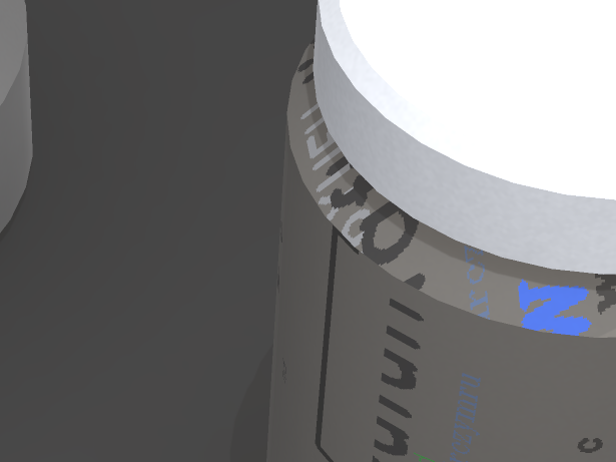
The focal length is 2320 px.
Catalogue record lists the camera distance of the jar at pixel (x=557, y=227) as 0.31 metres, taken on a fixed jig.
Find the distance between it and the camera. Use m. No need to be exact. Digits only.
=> 0.31
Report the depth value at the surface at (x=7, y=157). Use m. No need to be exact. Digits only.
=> 0.49
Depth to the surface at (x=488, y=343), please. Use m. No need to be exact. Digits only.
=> 0.32
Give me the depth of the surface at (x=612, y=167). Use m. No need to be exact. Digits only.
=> 0.31
